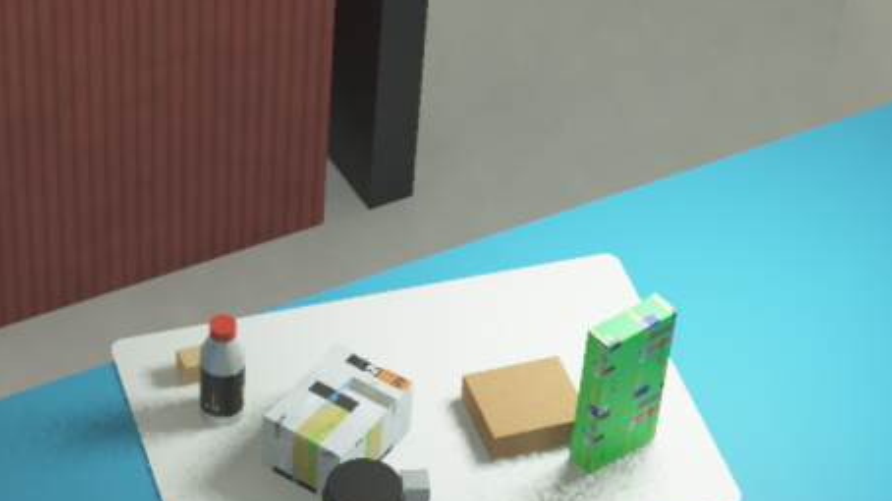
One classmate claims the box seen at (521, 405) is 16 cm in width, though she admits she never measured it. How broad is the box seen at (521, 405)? approx. 12 cm
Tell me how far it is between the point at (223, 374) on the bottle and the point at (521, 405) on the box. approx. 33 cm
